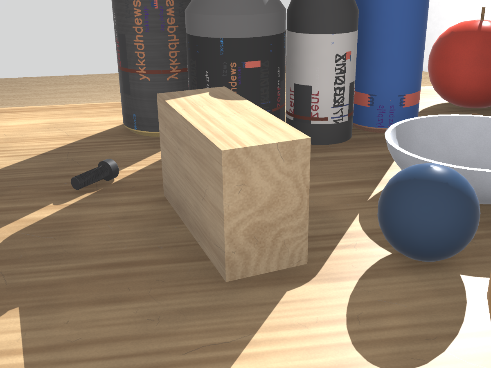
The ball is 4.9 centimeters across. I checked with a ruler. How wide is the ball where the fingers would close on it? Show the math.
Actual span = 4.9 cm (your figure)
Answer: 4.9 cm
